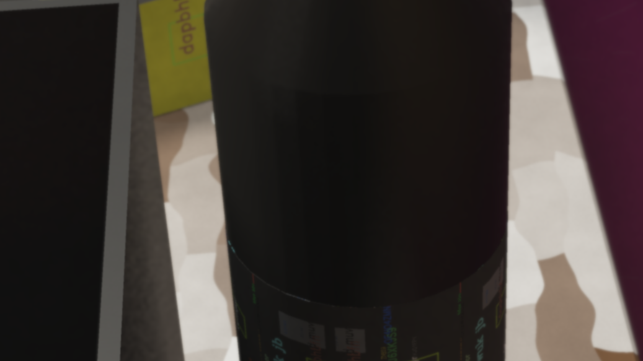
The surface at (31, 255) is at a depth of 24.2 in.
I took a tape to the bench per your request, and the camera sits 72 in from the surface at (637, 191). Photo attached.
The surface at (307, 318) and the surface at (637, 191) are 51.9 in apart.
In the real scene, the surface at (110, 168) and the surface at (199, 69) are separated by 15.1 in, point to point.
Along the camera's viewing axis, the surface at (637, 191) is 72 in out.
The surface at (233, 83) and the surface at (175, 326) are 5.3 in apart.
